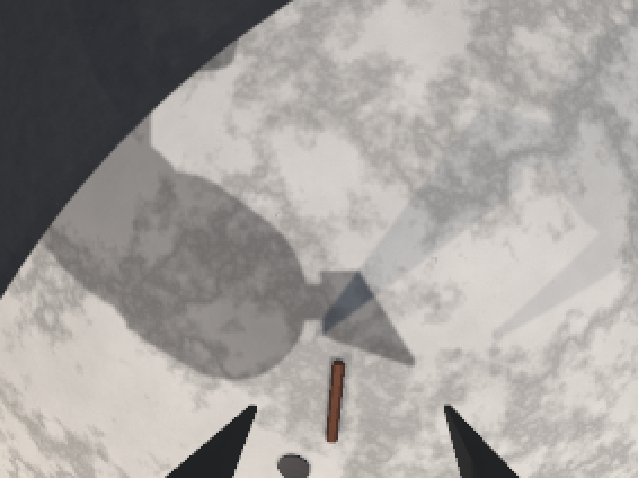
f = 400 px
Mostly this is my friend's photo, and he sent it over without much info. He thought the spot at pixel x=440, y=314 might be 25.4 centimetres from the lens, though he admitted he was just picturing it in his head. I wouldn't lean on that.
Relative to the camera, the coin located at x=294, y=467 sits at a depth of 21.2 centimetres.
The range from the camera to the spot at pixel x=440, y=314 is 19.1 centimetres.
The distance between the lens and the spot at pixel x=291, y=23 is 18.6 centimetres.
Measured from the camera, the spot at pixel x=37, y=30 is 112.4 centimetres away.
